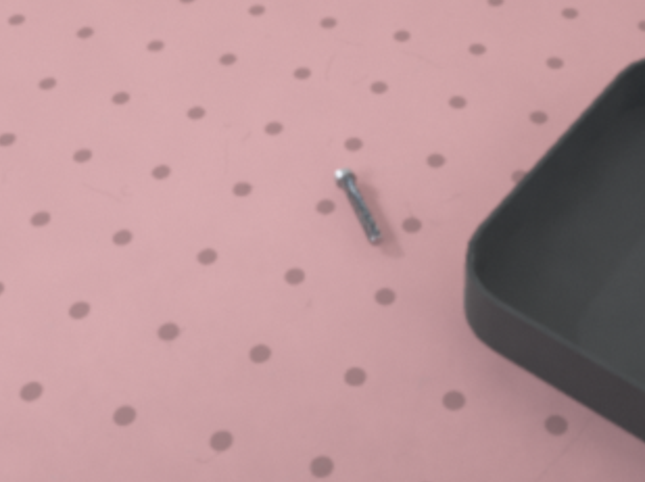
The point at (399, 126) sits 44.5 cm from the camera.
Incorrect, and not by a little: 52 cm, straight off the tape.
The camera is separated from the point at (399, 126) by 52 cm.
